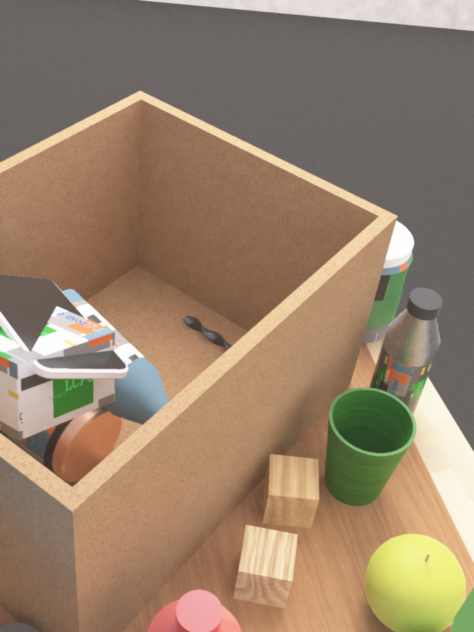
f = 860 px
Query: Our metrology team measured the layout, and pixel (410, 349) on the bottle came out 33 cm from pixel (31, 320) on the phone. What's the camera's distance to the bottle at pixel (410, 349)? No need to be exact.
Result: Depth: 76 cm.
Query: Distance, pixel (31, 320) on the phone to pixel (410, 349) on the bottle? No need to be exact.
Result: Based on your figure, 33 cm.
